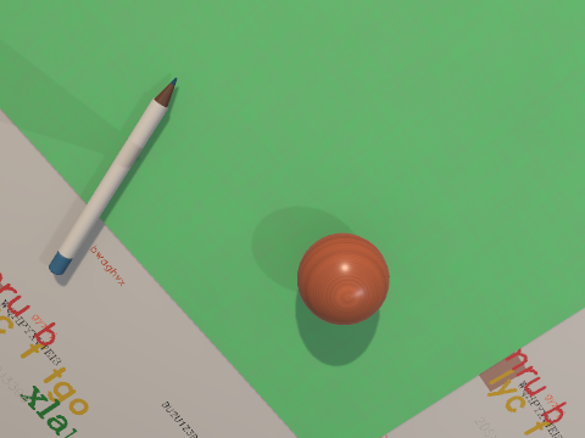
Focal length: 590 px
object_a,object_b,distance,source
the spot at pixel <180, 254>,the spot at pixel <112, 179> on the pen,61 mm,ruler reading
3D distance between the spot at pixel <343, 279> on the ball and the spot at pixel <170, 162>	121 mm
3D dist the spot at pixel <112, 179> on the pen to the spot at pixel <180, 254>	61 mm
